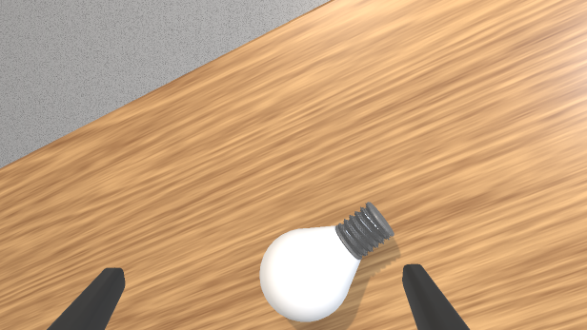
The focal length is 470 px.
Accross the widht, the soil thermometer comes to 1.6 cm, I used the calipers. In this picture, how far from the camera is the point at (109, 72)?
I'd say 125.8 cm.

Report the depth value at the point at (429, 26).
About 29.9 cm.

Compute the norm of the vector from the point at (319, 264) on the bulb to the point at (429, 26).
Looks like 16.5 cm.

